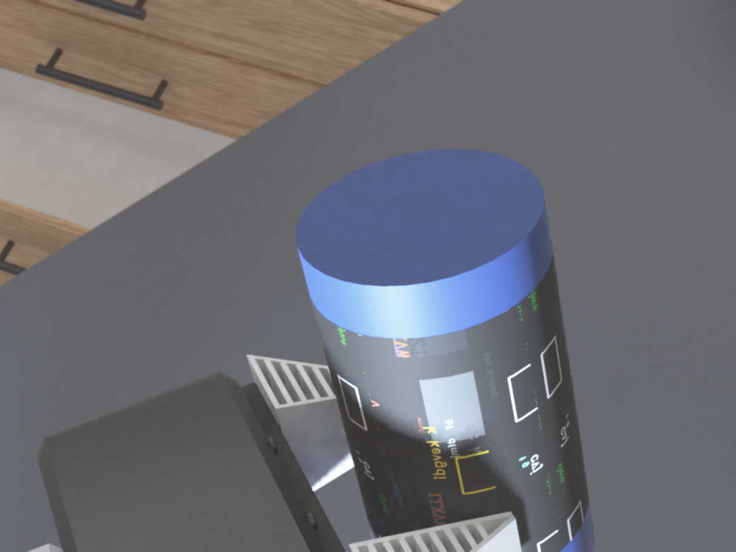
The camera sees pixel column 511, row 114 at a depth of 92 cm.
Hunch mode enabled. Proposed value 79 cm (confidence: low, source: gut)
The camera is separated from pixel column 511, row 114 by 92 cm.
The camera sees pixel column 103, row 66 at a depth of 154.8 cm.
